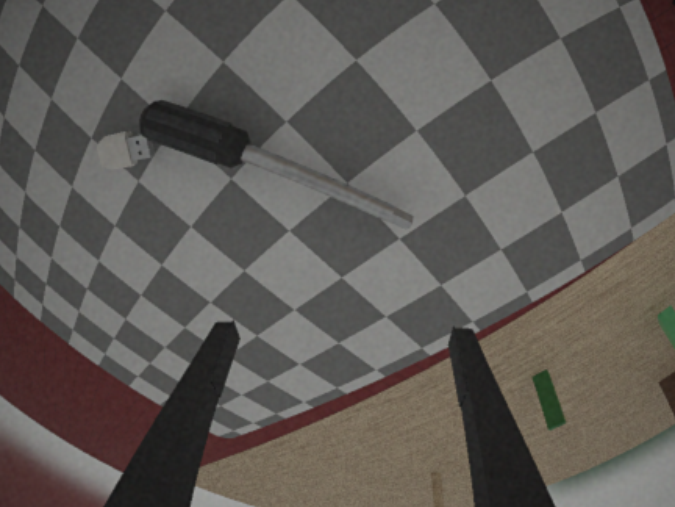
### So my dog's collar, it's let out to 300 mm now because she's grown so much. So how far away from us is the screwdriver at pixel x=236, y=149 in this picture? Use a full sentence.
The camera sees the screwdriver at pixel x=236, y=149 at a depth of 128 mm.

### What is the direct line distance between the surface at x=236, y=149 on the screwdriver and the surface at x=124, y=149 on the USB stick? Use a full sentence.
A string stretched from the surface at x=236, y=149 on the screwdriver to the surface at x=124, y=149 on the USB stick would measure 65 mm.

